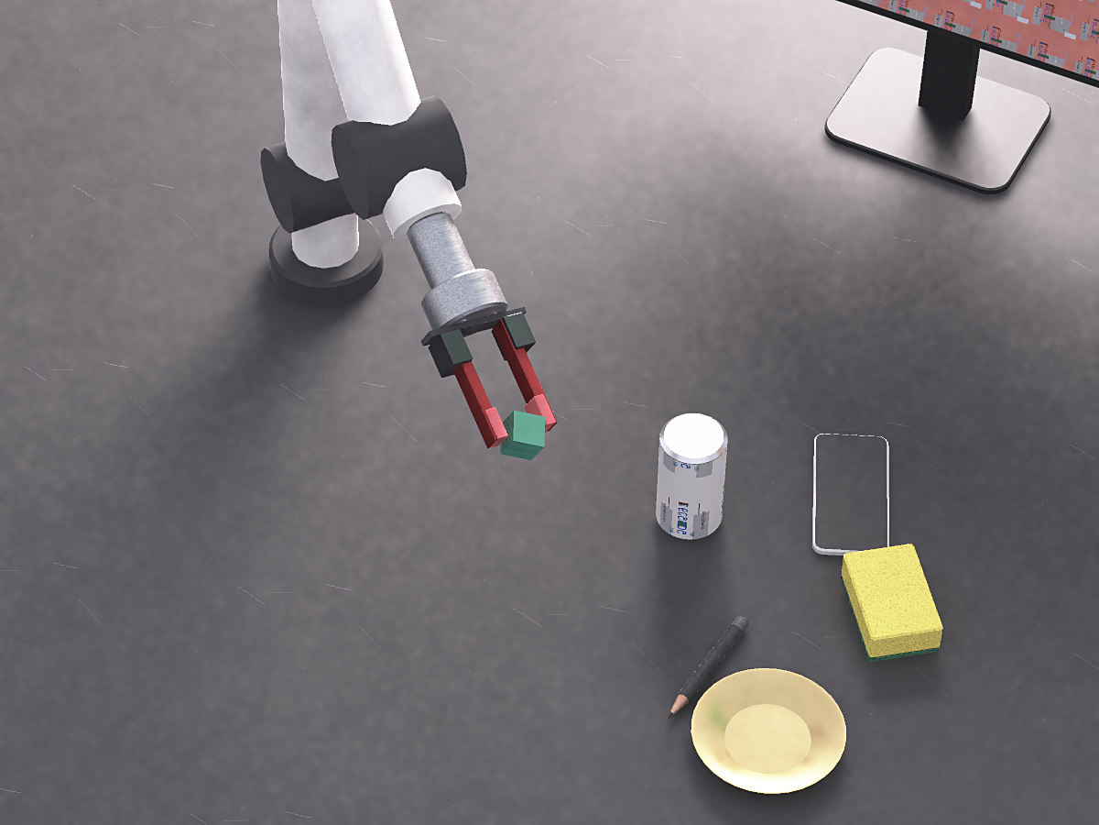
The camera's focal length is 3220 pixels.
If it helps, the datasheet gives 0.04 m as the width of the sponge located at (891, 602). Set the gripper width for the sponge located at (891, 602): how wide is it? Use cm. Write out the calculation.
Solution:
Actual size ≈ 4.0 cm (from the question)
Answer: 4.0 cm
